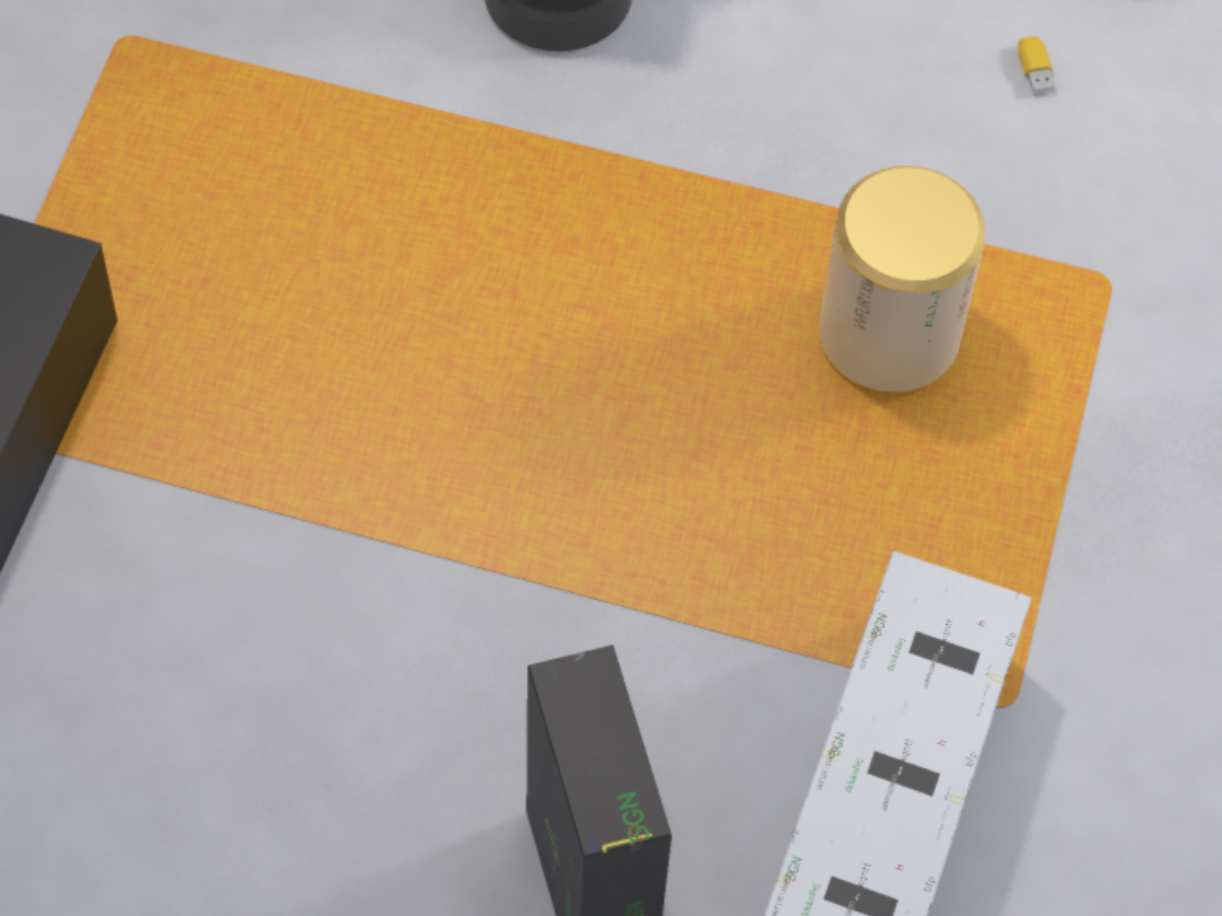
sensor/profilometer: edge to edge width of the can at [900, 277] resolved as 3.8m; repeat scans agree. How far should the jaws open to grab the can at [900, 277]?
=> Roughly 0.07m. The 3.8m figure must have the wrong number or unit.
